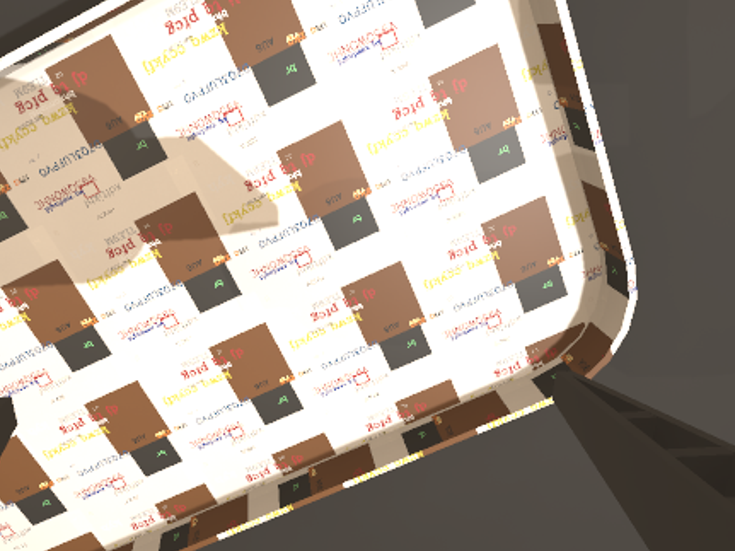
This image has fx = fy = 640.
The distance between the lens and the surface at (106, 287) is 8.6 inches.
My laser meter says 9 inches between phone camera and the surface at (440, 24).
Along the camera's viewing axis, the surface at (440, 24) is 9 inches out.
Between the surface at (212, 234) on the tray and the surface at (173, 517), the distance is 5.4 inches.
